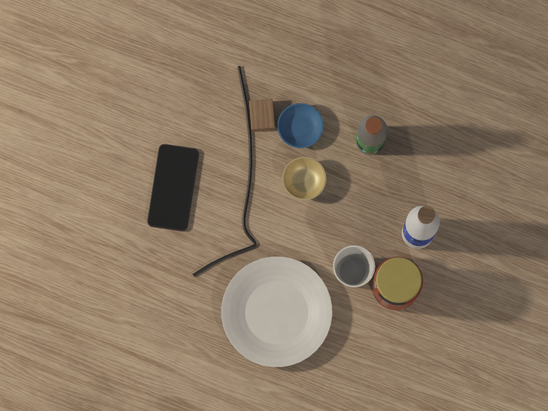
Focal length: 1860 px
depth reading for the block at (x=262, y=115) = 3.5 m
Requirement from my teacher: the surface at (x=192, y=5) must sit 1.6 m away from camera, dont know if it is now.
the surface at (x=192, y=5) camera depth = 3.55 m
